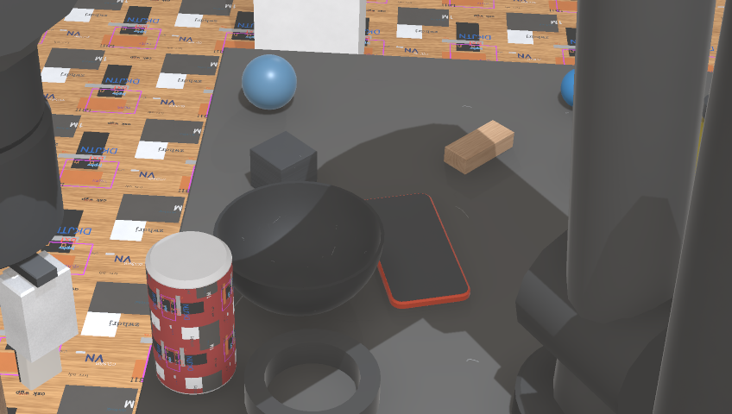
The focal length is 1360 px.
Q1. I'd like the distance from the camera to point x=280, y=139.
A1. 1288 millimetres.

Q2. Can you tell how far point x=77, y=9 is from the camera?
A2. That's 3300 millimetres.

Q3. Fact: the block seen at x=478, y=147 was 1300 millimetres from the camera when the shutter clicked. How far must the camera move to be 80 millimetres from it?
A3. That comes to 1220 millimetres.

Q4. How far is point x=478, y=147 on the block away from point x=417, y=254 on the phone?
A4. 161 millimetres

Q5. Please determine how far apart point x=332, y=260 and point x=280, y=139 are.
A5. Straight line: 142 millimetres.

